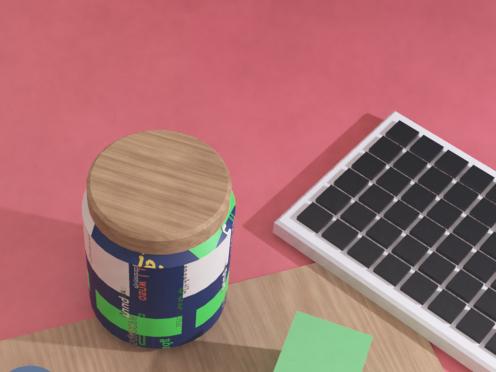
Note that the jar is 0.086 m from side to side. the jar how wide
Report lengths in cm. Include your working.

Physical span ≈ 8.6 cm (your figure)
No estimate is needed, so the answer is 8.6 cm.
